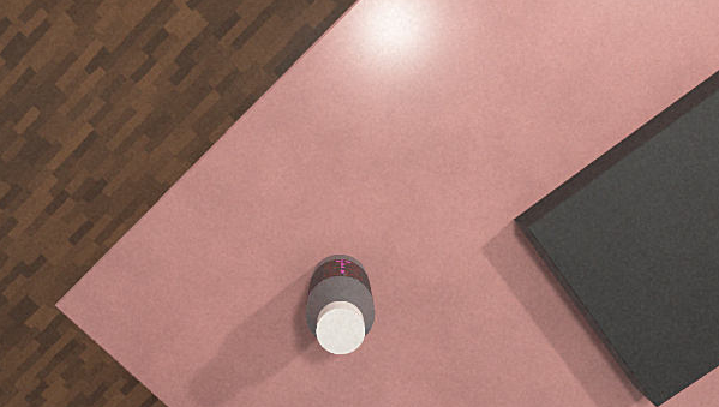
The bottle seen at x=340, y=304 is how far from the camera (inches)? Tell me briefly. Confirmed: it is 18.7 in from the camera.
The depth is 18.7 in.

